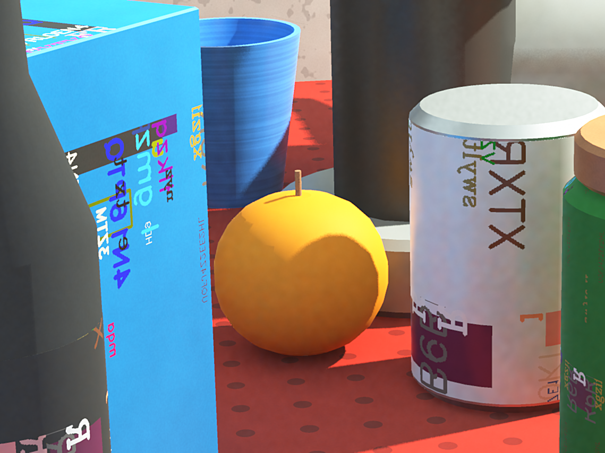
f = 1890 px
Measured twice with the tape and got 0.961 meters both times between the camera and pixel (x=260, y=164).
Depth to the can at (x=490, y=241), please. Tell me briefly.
That's 0.678 meters.
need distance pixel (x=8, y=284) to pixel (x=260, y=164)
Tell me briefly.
I get 0.525 meters.
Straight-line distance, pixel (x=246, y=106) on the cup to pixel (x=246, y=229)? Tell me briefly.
Straight line: 0.213 meters.
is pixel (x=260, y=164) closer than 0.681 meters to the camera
no
